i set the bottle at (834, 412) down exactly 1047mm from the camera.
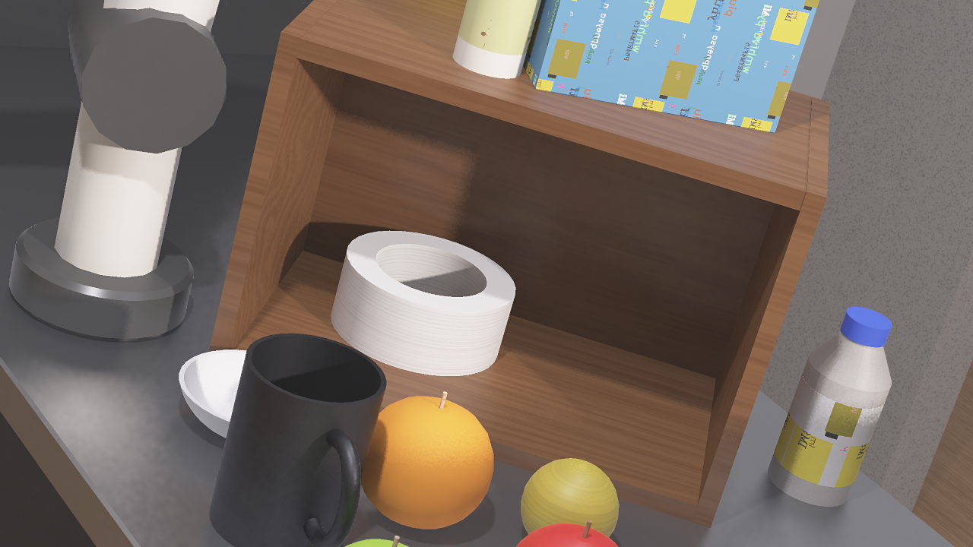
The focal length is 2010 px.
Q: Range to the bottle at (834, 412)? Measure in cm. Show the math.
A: Distance from the camera = 104.7 cm (as stated)
So the depth is 104.7 cm.
